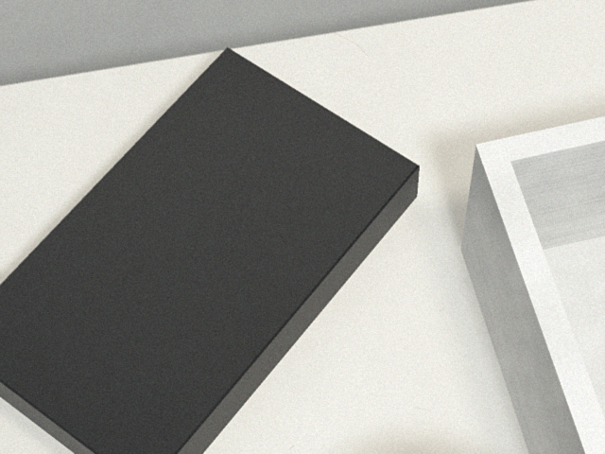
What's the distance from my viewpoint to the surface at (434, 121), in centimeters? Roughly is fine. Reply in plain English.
The range from the camera to the surface at (434, 121) is 59 cm.
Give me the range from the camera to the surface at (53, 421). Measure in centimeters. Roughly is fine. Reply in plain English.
The z-distance from the camera to the surface at (53, 421) is 50 cm.
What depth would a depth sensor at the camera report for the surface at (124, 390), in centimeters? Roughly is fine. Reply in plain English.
The camera sees the surface at (124, 390) at a depth of 51 cm.
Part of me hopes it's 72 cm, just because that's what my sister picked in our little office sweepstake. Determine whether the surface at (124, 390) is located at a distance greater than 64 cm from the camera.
no
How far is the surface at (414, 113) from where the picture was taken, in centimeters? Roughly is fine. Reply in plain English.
The surface at (414, 113) has a depth from the camera of 59 cm.
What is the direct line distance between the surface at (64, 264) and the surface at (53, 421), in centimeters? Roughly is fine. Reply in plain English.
The segment joining the surface at (64, 264) and the surface at (53, 421) has a length of 6 cm.
